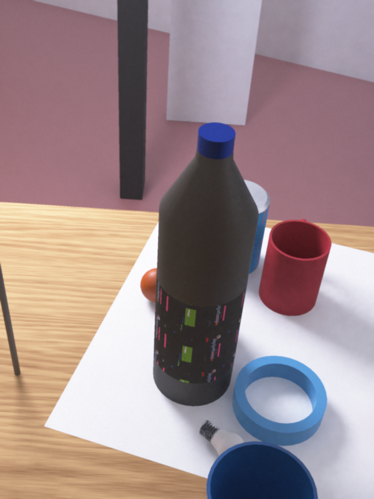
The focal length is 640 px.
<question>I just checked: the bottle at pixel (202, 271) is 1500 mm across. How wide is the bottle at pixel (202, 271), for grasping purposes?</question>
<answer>It looks closer to 86 mm, so I'd double-check that 1500 mm.</answer>
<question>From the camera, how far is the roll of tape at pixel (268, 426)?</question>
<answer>Around 640 mm.</answer>
